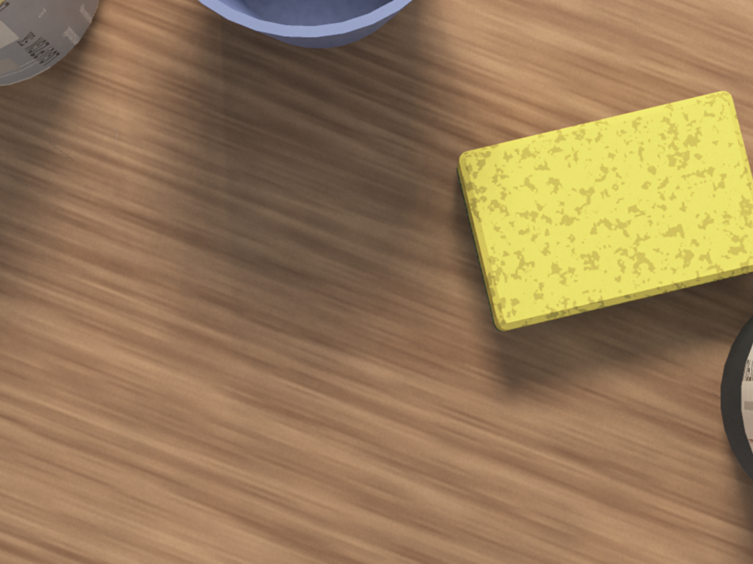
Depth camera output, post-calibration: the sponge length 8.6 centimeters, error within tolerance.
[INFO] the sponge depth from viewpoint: 64.1 centimeters
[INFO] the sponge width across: 5.5 centimeters
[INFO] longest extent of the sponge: 8.6 centimeters
